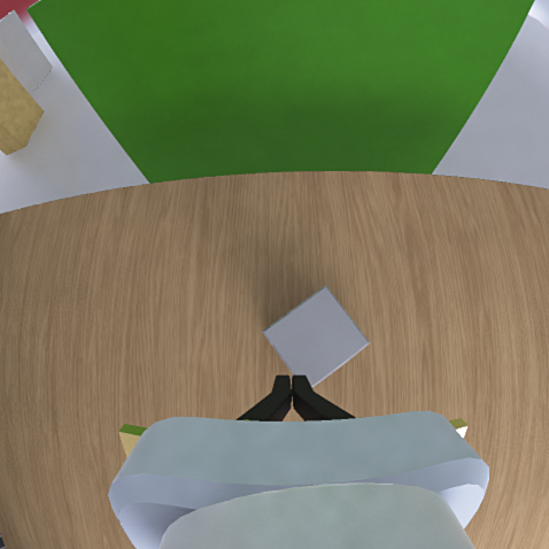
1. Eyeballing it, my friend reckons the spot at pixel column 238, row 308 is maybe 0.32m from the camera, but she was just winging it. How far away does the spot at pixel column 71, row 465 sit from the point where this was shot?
0.197m.
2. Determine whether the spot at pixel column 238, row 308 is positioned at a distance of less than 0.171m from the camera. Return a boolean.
False
